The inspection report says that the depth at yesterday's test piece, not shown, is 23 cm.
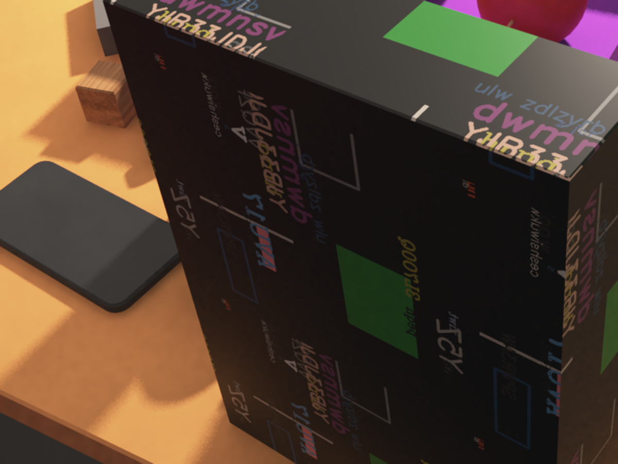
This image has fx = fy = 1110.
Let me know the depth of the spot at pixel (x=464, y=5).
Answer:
90 cm or so.
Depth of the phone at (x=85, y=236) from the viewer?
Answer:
Roughly 76 cm.
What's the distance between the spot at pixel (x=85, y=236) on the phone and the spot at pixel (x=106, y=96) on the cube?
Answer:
My estimate is 13 cm.
